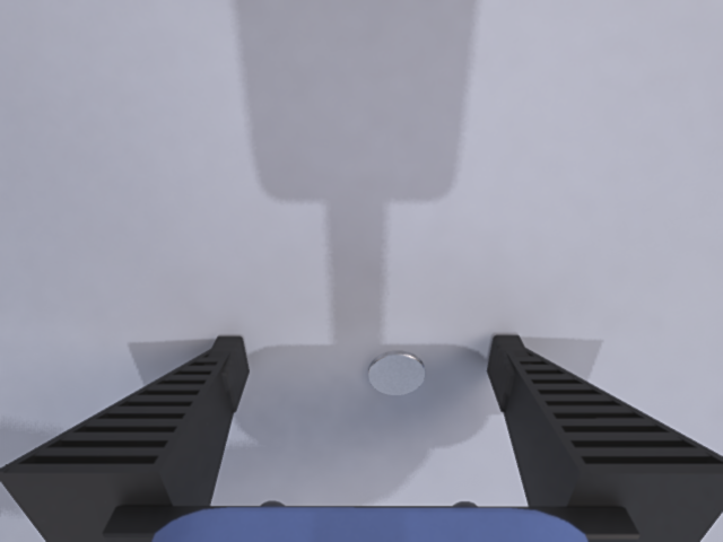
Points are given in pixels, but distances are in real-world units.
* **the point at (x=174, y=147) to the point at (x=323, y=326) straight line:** 6.2 centimeters
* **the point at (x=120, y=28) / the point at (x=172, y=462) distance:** 8.7 centimeters
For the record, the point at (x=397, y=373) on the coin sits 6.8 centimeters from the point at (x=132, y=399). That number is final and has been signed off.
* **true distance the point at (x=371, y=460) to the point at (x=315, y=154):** 10.9 centimeters
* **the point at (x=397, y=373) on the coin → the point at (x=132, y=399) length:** 6.8 centimeters
